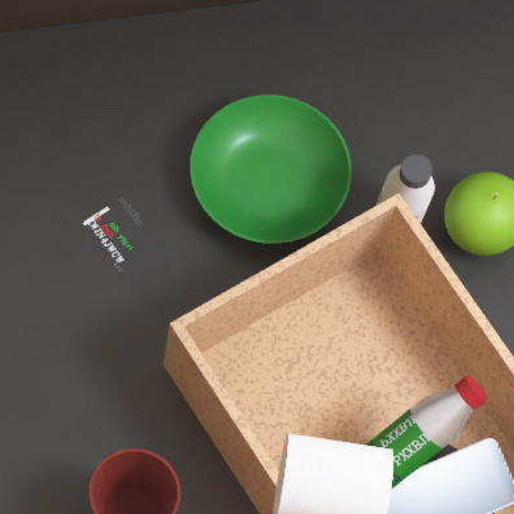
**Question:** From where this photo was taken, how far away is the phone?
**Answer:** Roughly 193 centimeters

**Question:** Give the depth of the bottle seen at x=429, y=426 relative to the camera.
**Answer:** Roughly 184 centimeters

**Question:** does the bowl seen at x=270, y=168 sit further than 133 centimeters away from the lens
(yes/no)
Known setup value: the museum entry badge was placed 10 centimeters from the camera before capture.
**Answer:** Yes

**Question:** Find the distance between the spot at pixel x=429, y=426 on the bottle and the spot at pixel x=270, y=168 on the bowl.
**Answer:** Roughly 37 centimeters

